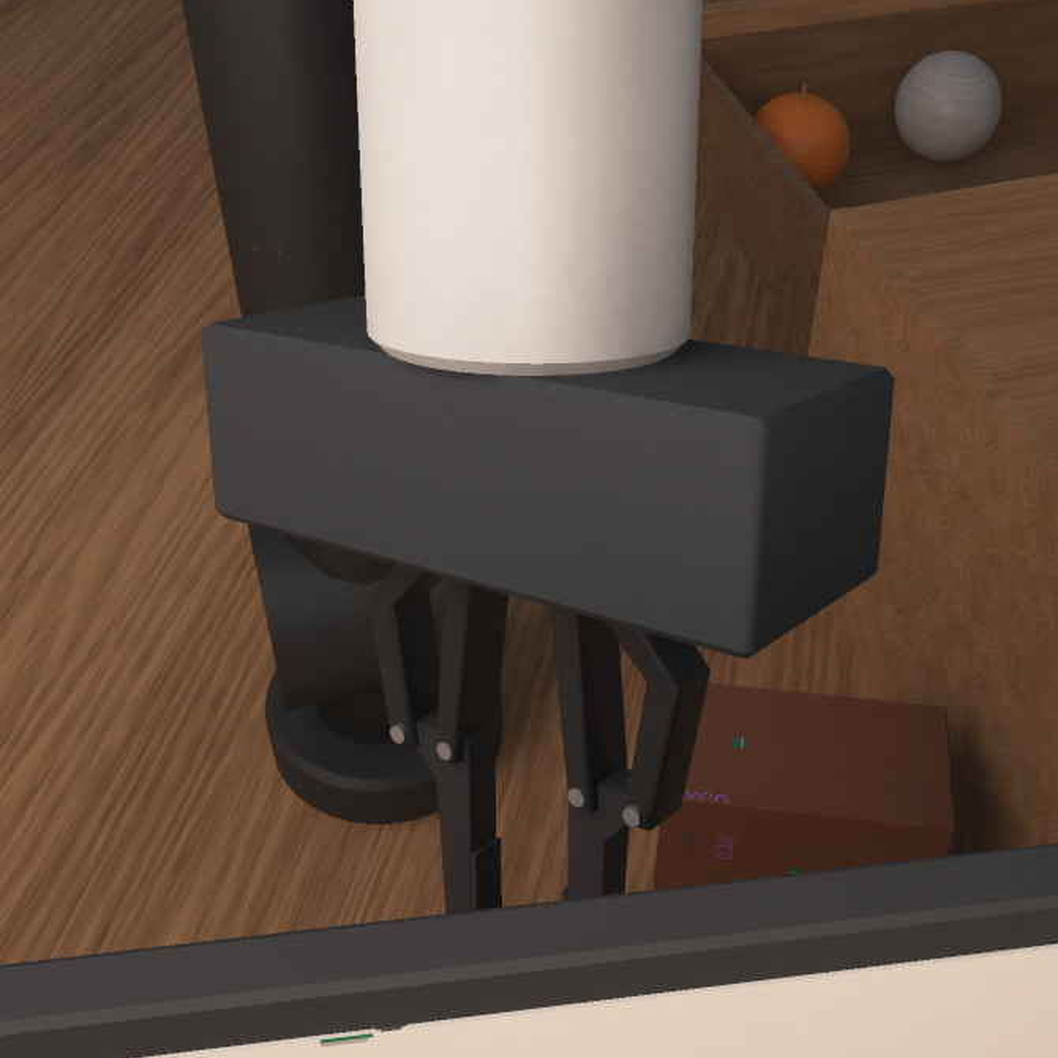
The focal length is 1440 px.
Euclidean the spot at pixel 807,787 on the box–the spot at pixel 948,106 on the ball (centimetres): 48
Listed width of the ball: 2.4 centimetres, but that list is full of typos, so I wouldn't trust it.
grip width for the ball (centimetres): 6.4
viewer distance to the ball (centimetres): 89.2
